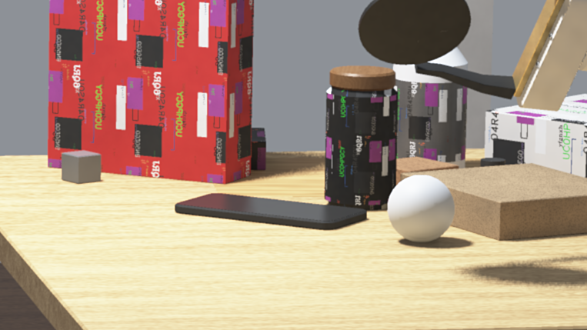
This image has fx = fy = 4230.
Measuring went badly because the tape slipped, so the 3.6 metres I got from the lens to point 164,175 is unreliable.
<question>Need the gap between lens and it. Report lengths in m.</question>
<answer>3.9 metres</answer>
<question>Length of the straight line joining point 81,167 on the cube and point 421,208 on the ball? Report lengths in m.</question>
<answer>0.42 metres</answer>
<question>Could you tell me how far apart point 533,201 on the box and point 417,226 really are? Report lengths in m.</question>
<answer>0.12 metres</answer>
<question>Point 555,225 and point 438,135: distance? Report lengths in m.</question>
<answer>0.3 metres</answer>
